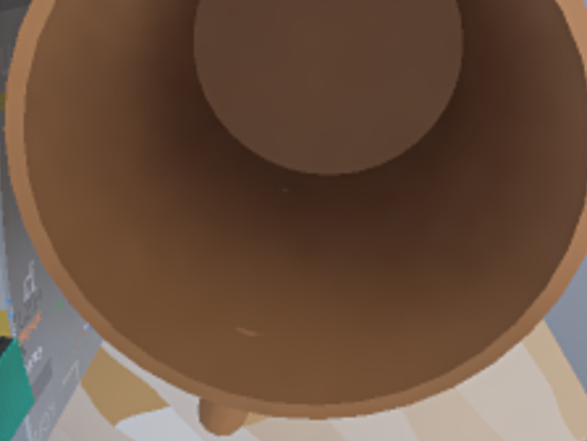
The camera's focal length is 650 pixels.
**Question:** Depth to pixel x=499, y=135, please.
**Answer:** 12.5 centimetres

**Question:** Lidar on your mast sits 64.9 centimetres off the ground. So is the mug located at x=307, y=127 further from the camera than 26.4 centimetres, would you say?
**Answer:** nope

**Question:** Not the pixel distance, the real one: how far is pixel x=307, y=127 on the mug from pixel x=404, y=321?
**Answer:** 8.7 centimetres

